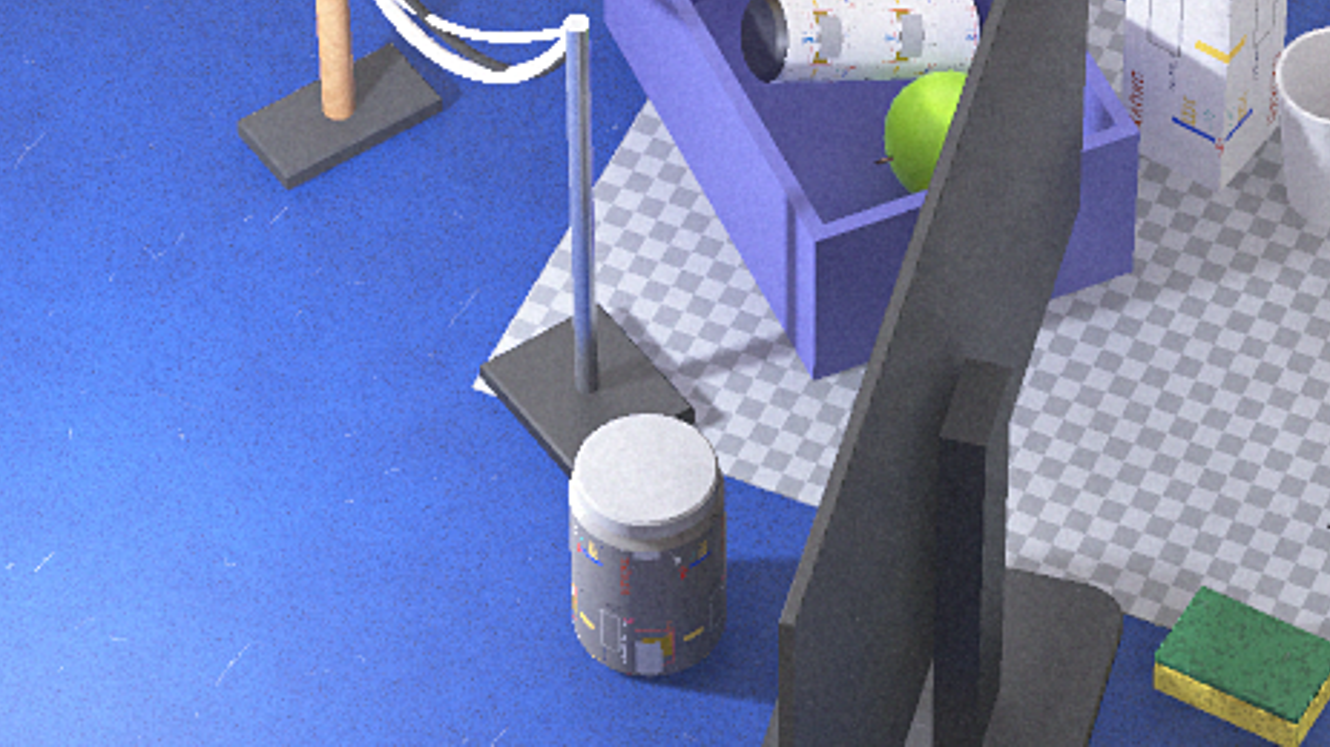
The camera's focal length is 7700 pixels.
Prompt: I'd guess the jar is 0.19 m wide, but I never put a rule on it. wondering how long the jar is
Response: 0.15 m

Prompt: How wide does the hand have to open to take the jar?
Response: 0.08 m

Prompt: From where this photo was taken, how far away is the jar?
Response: 4.12 m

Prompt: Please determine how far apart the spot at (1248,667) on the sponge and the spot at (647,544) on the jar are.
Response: 0.34 m

